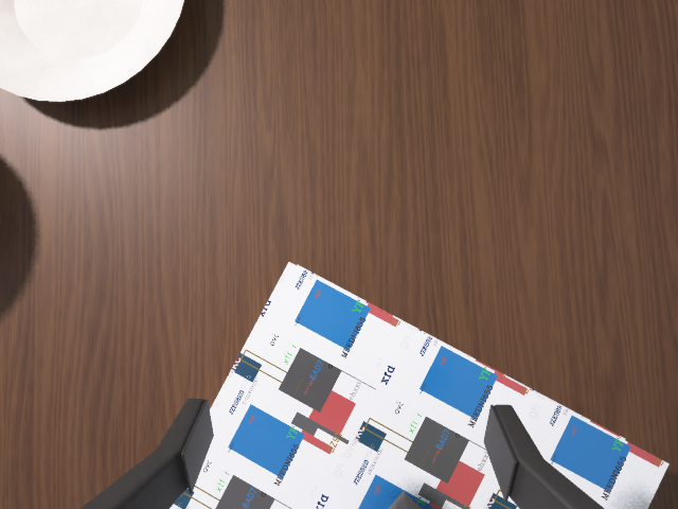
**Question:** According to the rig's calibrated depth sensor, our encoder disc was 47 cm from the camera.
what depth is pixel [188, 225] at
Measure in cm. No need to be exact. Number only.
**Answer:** 25

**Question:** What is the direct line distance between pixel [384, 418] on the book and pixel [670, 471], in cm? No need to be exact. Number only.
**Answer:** 17

